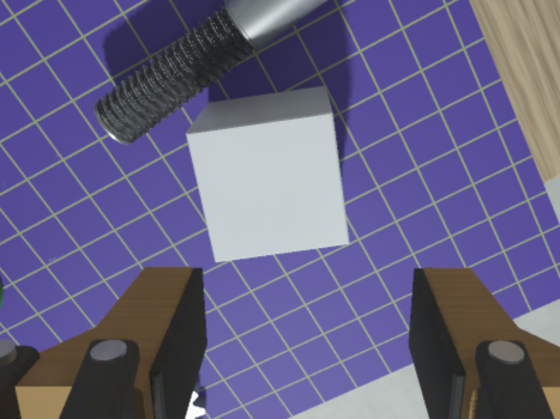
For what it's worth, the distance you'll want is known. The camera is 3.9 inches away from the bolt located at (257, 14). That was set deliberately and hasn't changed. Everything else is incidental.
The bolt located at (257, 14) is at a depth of 3.9 inches.
